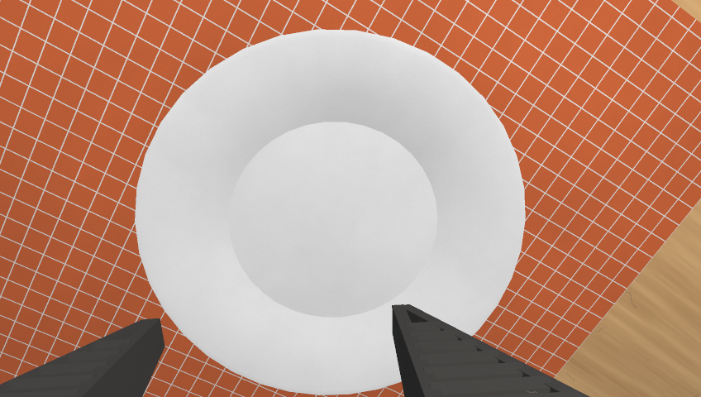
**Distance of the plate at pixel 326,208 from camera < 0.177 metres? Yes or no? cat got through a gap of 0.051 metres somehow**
No

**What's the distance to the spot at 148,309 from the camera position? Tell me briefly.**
Depth: 0.244 metres.

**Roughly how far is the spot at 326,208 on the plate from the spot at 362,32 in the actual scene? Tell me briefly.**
About 0.086 metres, straight-line.

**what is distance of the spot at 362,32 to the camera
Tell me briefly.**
That's 0.192 metres.

